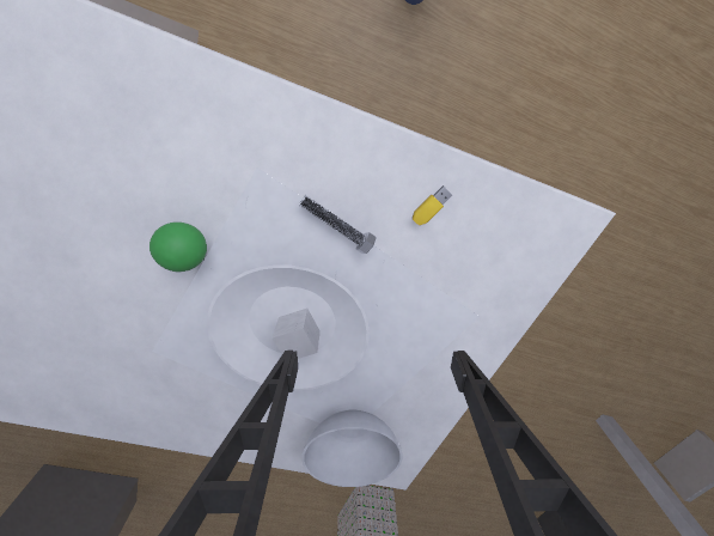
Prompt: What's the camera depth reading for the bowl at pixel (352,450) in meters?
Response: 0.451m

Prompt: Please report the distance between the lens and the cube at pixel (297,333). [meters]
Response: 0.315m

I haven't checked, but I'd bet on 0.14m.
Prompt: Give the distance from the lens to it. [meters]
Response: 0.315m

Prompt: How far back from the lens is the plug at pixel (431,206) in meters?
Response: 0.285m

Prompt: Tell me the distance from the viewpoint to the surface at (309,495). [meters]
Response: 2.28m

